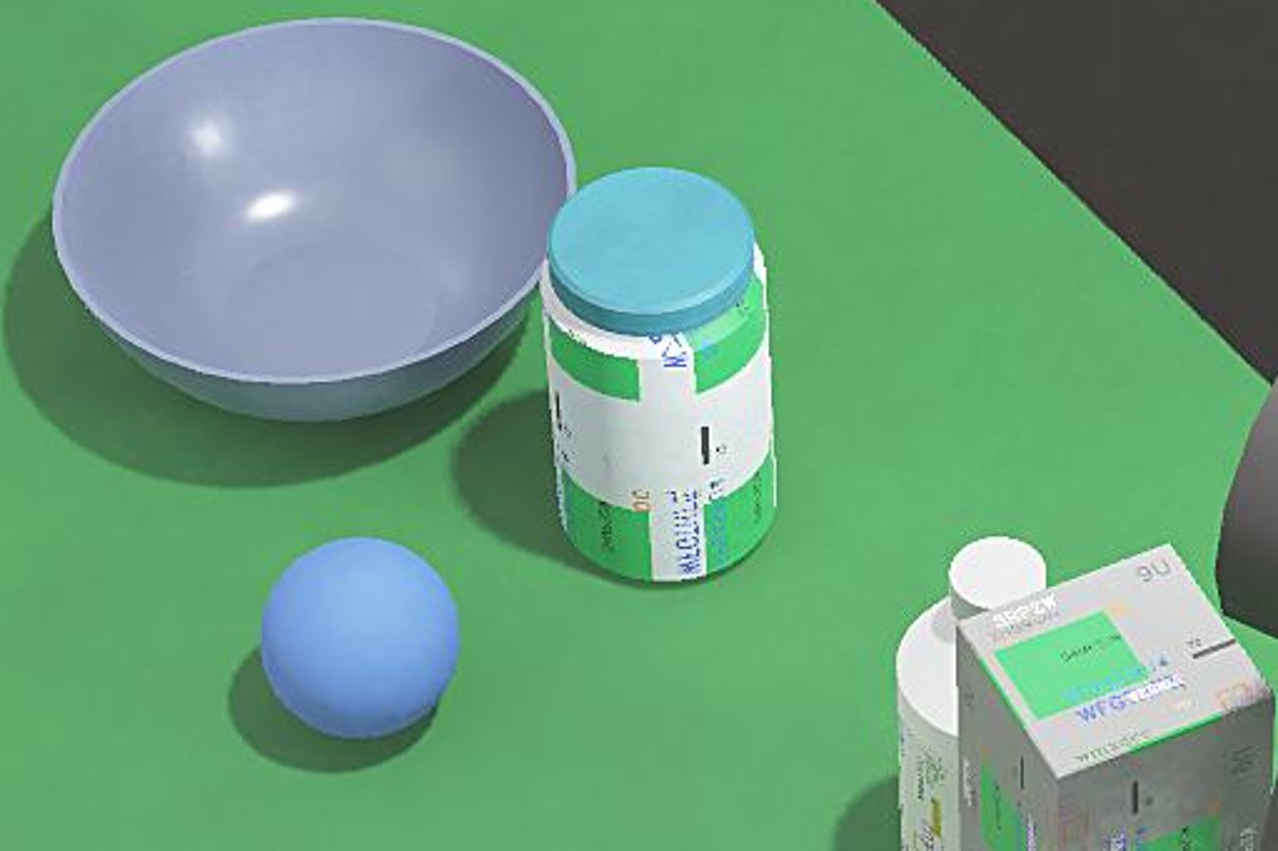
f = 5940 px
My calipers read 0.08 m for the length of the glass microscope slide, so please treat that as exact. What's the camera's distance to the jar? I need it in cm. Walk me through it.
True size ≈ 14.5 cm
Edges: (647, 168), (668, 579)
Apparent size = sqrt((668 - 647)^2 + (579 - 168)^2) = 412 px
Depth = focal length * true size / apparent size = 5940 * 14.5 / 412 = 209.1 cm
